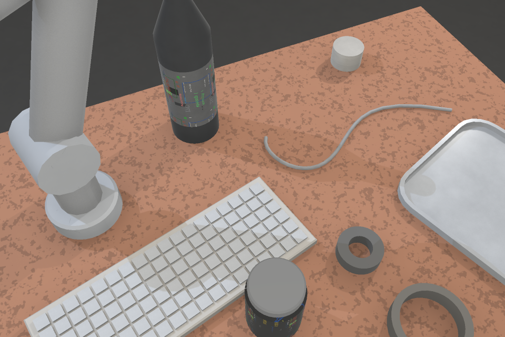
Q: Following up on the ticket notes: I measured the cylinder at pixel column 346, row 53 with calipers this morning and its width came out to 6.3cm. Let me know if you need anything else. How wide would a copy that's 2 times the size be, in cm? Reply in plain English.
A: Going by the figure you gave, it's 12.6cm.
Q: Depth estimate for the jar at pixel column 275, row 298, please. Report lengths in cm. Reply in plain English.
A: Depth: 59.7cm.
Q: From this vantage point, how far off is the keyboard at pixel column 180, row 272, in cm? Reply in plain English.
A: 72.3cm from the camera.
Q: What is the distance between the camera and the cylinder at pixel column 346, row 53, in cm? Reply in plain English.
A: 98.4cm from the camera.
